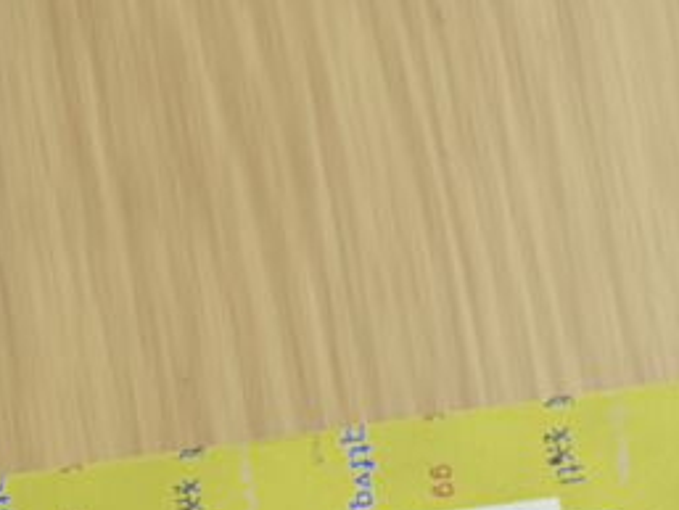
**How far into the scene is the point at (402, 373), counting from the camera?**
~252 mm

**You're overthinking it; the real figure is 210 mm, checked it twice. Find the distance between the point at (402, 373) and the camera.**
210 mm

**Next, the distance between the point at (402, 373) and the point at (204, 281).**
~36 mm

